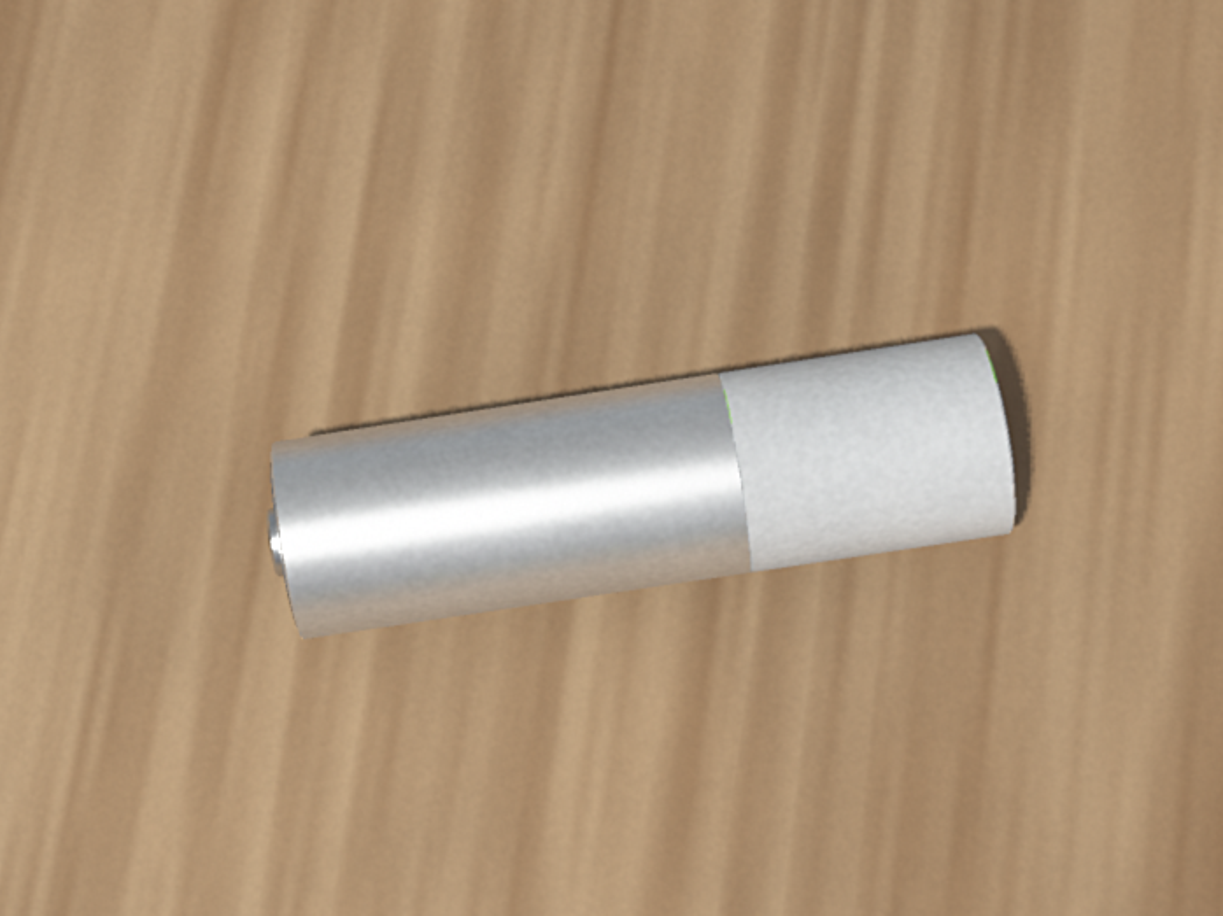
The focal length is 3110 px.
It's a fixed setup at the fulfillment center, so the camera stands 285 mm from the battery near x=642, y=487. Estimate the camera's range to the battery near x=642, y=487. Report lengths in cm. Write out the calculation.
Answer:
Distance from the camera ≈ 28.5 cm (as stated)
Answer: 28.5 cm
